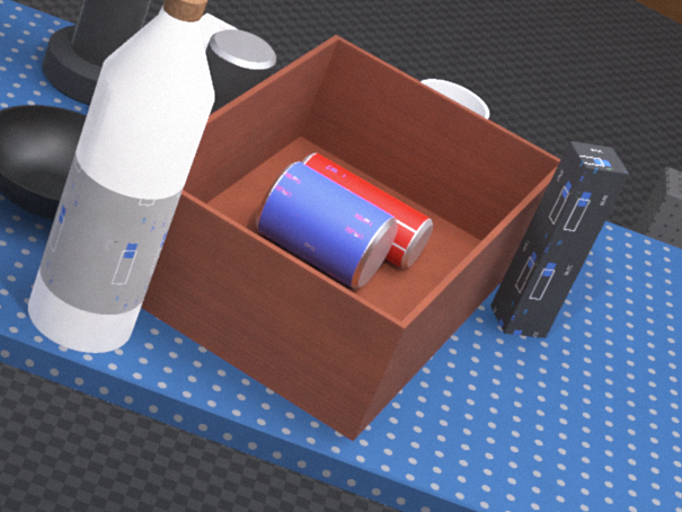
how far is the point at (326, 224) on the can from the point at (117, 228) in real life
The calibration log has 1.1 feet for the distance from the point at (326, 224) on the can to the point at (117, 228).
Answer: 1.1 feet.
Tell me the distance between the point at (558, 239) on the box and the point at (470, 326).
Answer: 0.5 feet.
